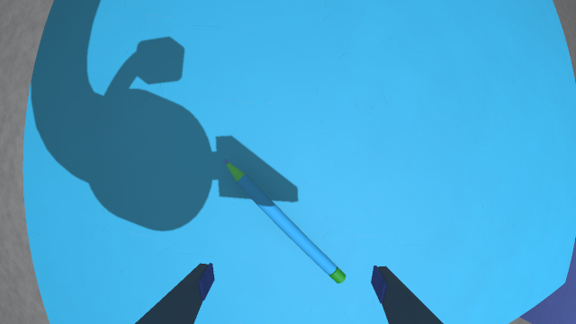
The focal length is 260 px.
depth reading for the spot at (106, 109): 6.5 inches
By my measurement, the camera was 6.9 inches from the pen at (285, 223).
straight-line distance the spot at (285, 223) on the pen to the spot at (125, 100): 6 inches
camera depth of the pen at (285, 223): 6.9 inches
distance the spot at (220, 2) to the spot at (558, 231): 21.9 inches
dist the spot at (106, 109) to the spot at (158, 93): 1.8 inches
